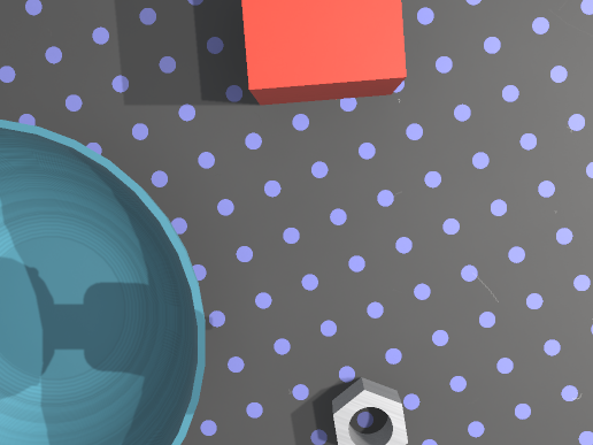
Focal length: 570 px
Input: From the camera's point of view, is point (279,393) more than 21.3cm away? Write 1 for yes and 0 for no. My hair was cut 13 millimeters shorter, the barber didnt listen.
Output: 1
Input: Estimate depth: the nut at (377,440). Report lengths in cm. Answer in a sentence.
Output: It's roughly 27cm from the lens.
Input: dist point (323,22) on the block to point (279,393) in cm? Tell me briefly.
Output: approx 17.4cm
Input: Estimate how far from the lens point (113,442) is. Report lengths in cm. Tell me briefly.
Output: Somewhere near 25.9cm.
